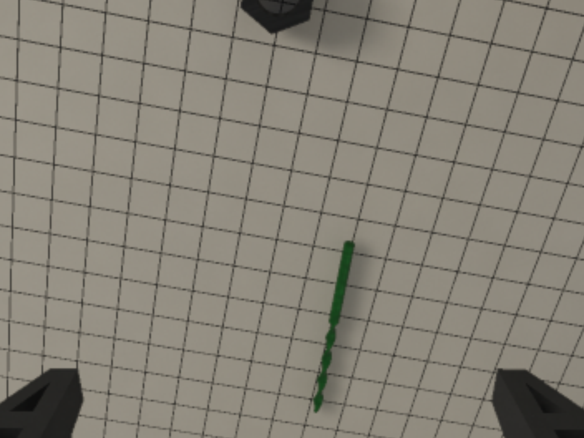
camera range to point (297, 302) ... 179 millimeters
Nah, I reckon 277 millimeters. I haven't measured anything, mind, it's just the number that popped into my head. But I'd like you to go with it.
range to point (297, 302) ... 179 millimeters
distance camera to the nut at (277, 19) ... 138 millimeters
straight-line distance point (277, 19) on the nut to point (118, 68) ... 43 millimeters
